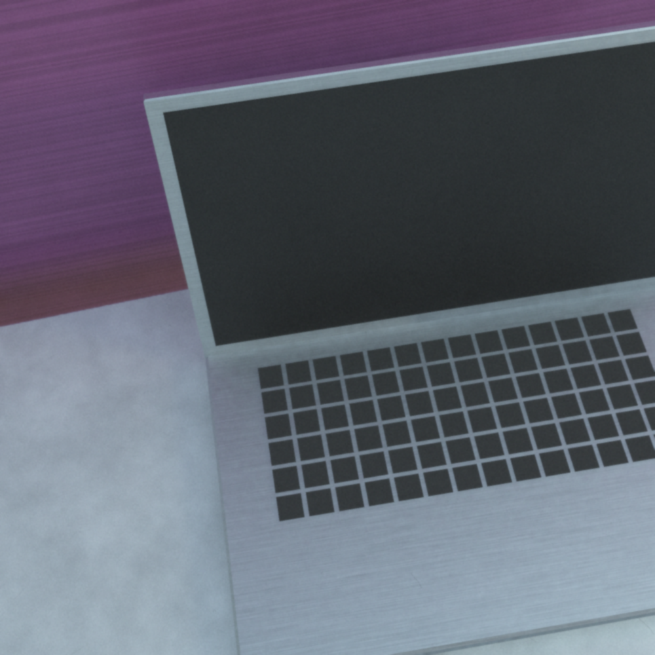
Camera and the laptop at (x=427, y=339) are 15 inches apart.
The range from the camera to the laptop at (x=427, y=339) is 15 inches.
